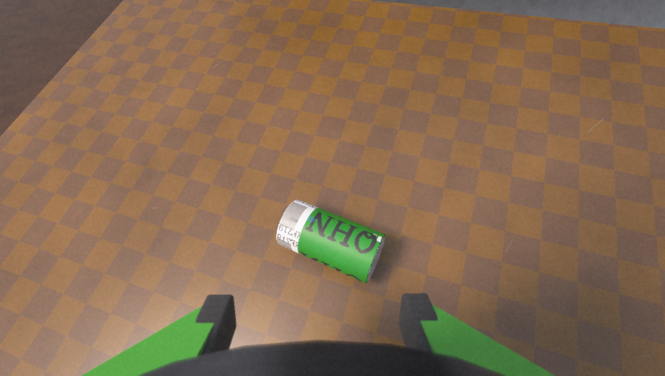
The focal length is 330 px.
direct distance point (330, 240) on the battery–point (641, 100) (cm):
21.1
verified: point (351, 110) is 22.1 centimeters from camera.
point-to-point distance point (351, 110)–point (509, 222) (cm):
11.8
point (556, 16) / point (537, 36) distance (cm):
2.9
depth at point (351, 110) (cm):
22.1
